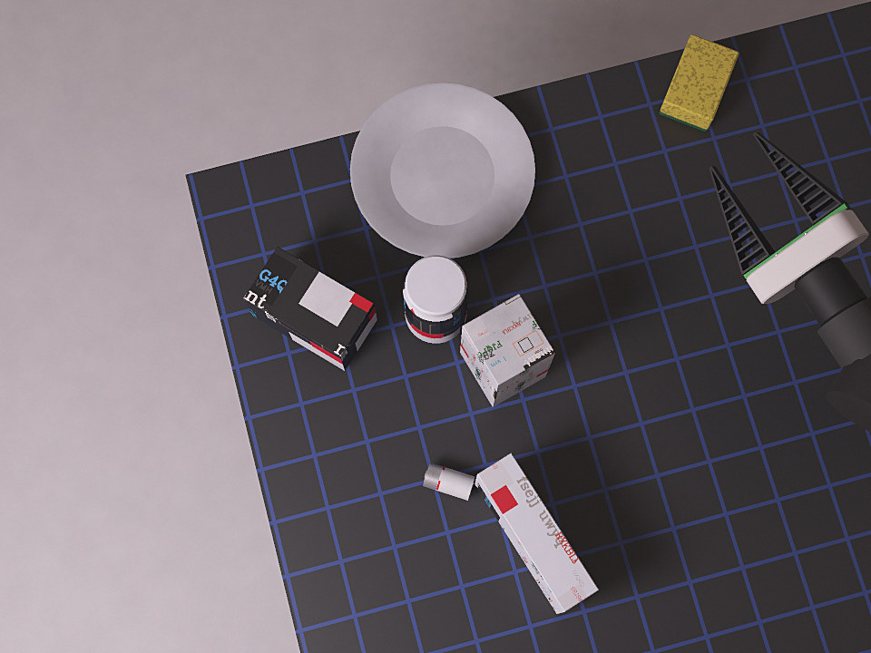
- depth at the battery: 1.43 m
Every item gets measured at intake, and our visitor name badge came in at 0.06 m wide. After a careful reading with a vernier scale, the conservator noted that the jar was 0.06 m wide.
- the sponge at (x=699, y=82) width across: 0.05 m
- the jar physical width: 0.06 m
